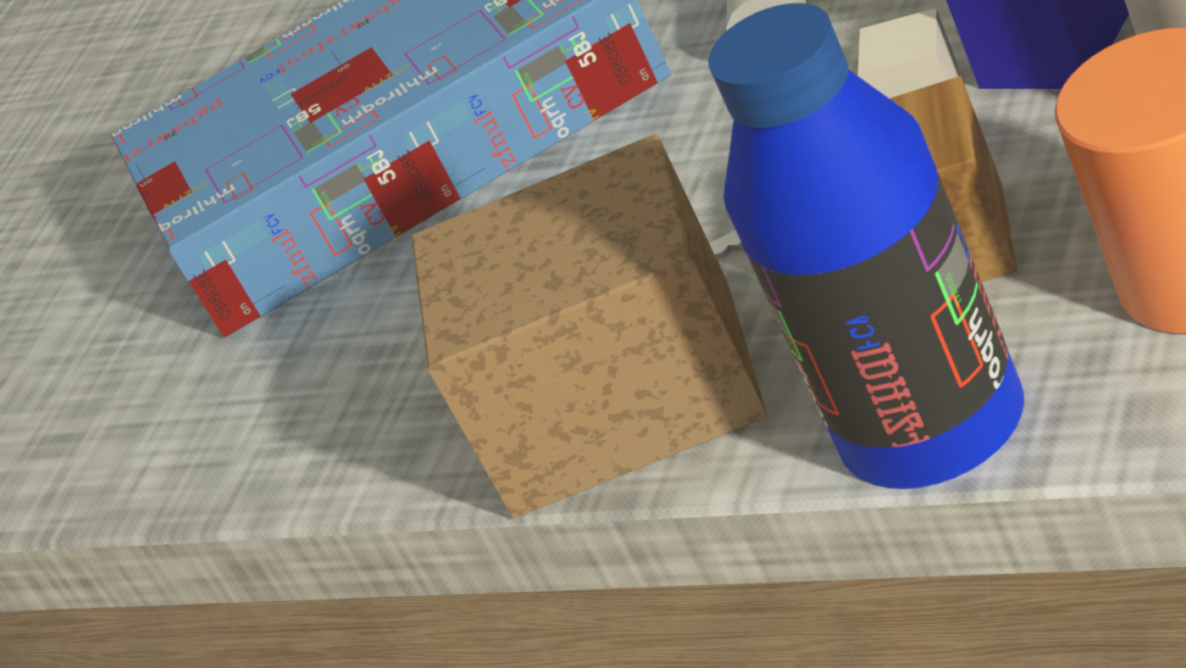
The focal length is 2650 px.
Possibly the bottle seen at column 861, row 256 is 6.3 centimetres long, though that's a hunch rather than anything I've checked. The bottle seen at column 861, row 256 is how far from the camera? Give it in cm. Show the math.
Physical size ≈ 12.9 cm
Endpoints: (759, 11), (949, 479)
Size in pixels = √((949 - 759)² + (479 - 11)²) = 505 px
Depth = focal length × physical size / size in pixels = 2650 × 12.9 / 505 = 67.7 cm
